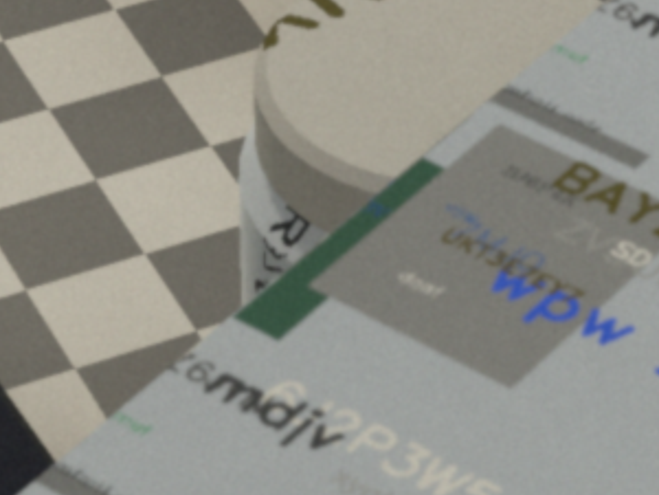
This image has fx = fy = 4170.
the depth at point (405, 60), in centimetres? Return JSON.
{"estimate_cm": 62}

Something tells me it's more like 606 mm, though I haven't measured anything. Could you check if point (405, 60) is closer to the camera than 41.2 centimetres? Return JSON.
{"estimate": false}

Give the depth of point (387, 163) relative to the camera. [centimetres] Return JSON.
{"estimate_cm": 60.2}

